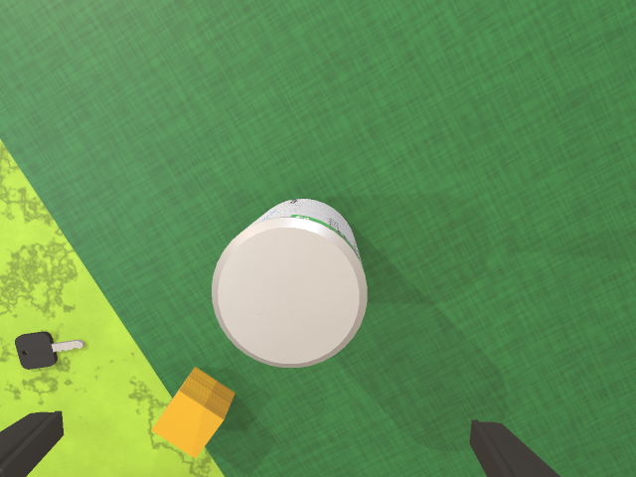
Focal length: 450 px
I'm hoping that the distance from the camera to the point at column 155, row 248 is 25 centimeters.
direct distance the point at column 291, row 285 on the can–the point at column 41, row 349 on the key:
24 centimeters
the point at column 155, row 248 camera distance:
32 centimeters
